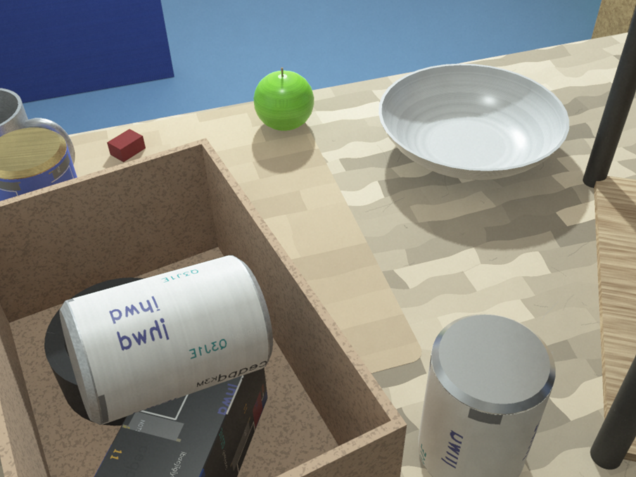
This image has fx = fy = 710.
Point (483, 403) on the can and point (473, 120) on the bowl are 44.9 centimetres apart.
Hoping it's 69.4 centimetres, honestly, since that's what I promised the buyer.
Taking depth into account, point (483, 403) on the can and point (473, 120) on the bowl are 44.9 centimetres apart.
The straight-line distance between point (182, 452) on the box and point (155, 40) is 195.6 centimetres.
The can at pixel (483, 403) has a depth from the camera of 40.9 centimetres.
